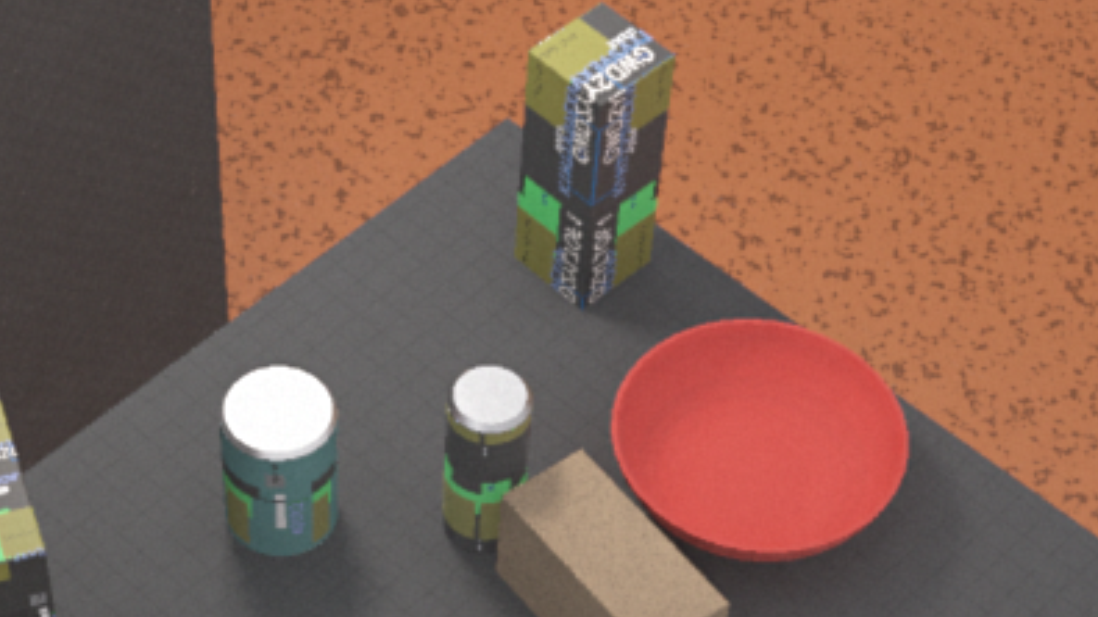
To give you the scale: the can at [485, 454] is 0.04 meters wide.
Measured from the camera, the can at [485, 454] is 1.4 meters away.
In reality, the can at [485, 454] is 0.04 meters wide.
